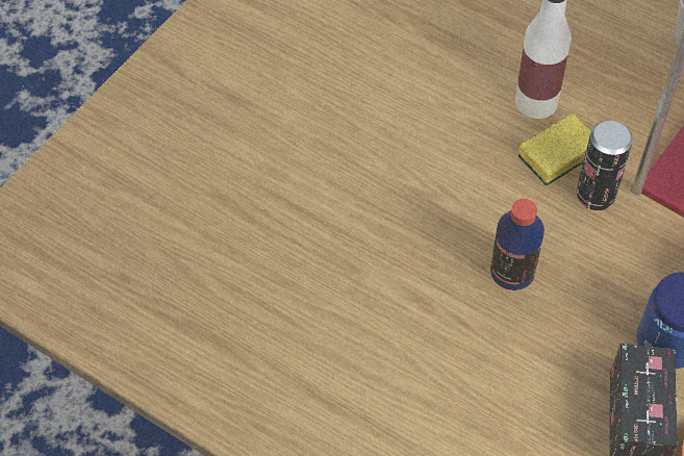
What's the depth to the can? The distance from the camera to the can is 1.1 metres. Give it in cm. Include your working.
Distance from the camera ~ 110.0 cm, as given
Answer: 110.0 cm
